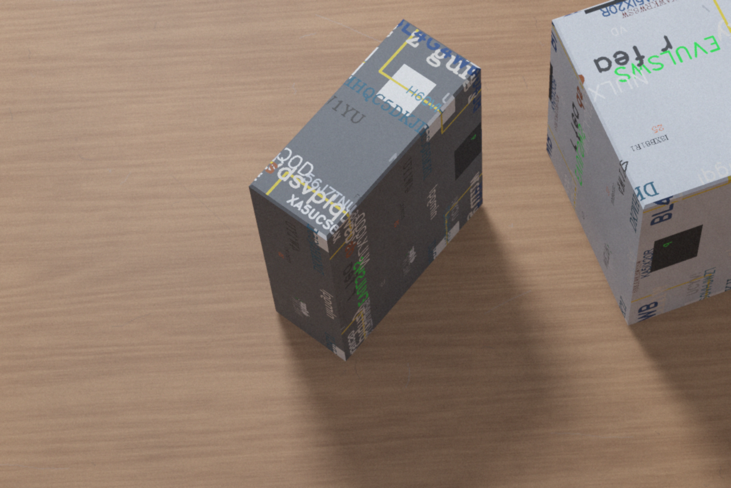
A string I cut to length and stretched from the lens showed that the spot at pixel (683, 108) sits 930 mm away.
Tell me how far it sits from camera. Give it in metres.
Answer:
0.93 meters
